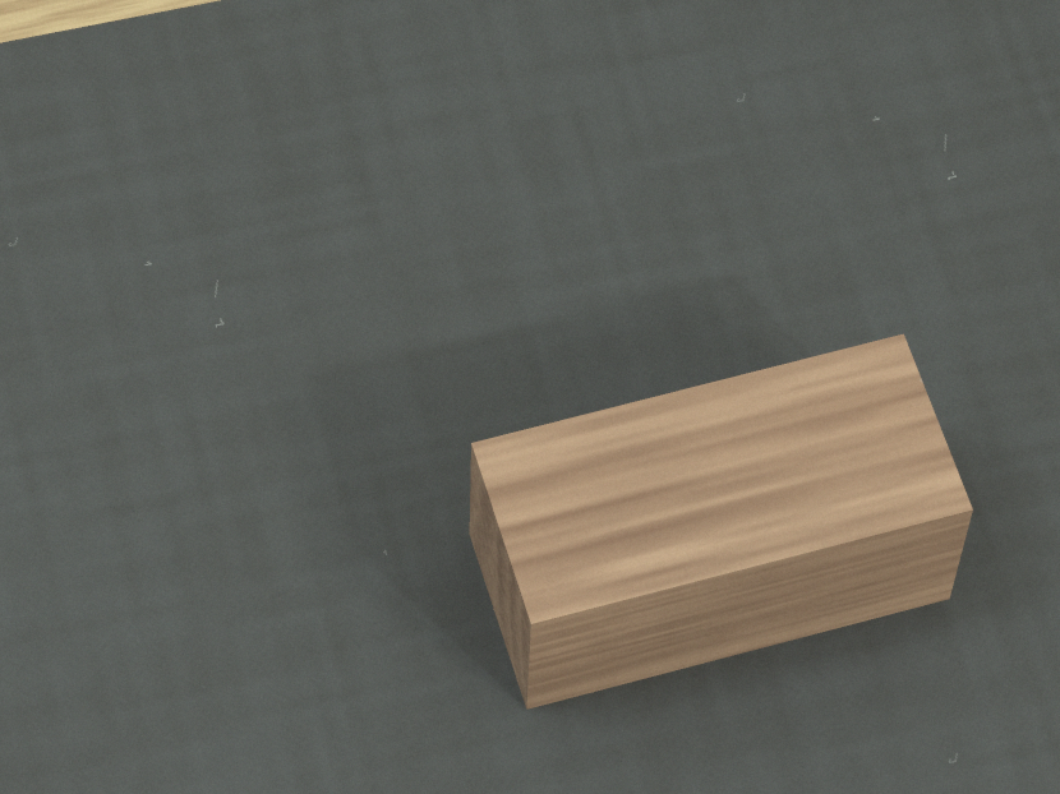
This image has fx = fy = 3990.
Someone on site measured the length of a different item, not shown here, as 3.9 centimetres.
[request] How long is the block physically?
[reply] 9.3 centimetres.
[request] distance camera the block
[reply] 74.4 centimetres.
